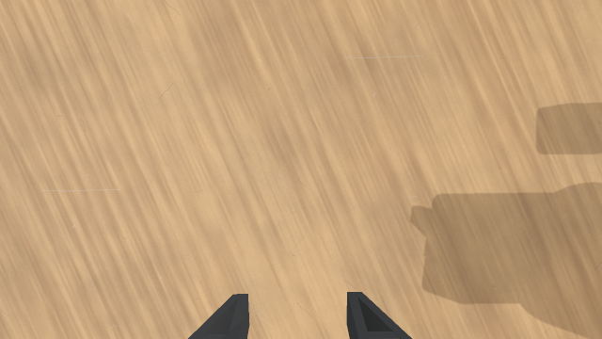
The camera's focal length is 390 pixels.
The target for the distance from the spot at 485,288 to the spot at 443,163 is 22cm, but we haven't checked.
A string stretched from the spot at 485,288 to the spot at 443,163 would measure 8.4cm.
